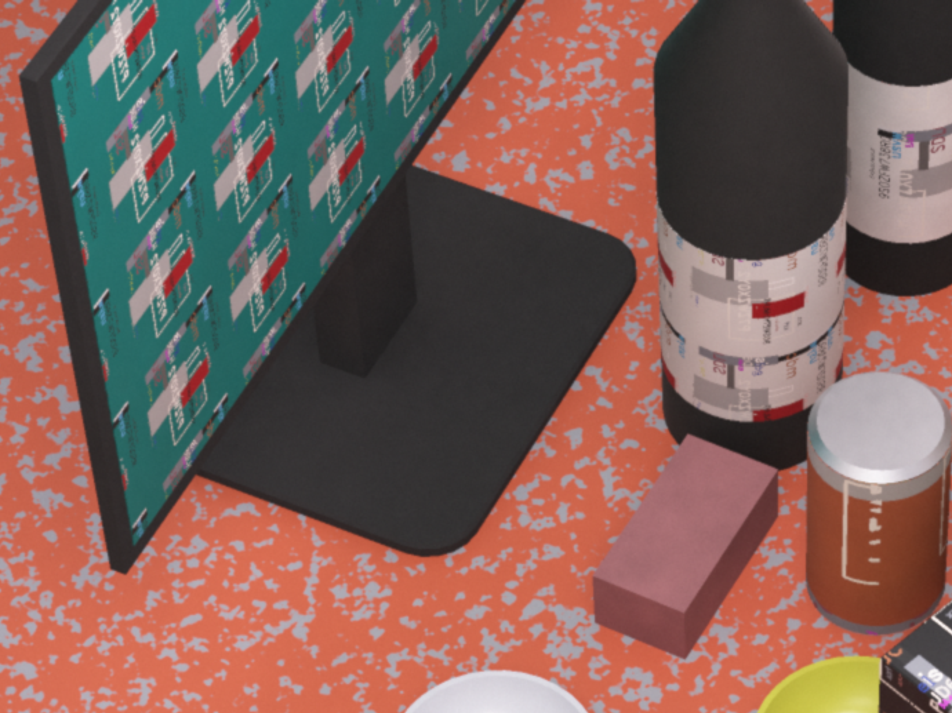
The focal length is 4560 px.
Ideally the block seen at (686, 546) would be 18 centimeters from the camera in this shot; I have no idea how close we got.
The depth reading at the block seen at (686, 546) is 213 centimeters.
